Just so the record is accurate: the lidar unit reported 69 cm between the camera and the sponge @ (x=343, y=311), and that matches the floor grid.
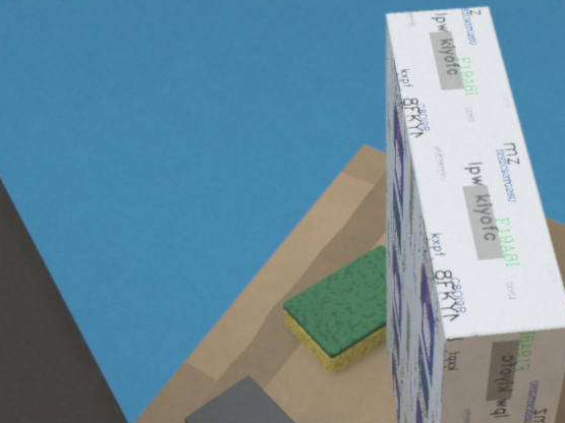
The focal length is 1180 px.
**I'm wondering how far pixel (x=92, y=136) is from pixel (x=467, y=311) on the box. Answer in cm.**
approximately 136 cm

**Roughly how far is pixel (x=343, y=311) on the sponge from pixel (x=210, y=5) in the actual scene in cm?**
approximately 128 cm

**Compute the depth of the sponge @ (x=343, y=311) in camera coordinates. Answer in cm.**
69 cm

